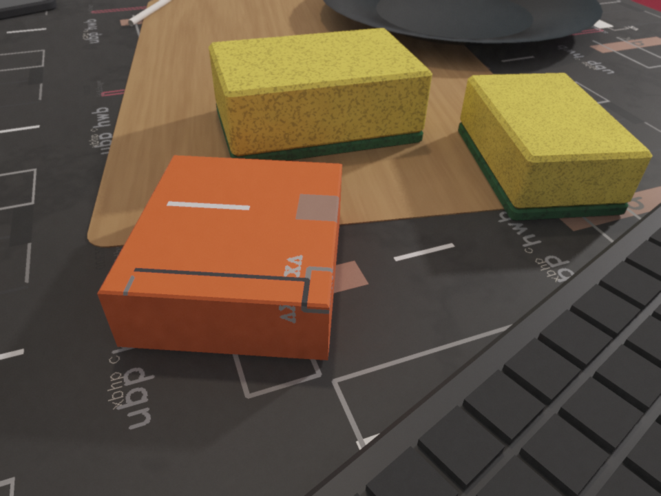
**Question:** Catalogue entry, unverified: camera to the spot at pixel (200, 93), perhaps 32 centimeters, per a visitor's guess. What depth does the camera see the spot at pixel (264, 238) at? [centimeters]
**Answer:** around 18.4 centimetres

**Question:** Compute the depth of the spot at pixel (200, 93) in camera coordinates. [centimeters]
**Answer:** around 33.3 centimetres

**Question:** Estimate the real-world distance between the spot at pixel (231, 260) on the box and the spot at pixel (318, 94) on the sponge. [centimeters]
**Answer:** around 11.4 centimetres

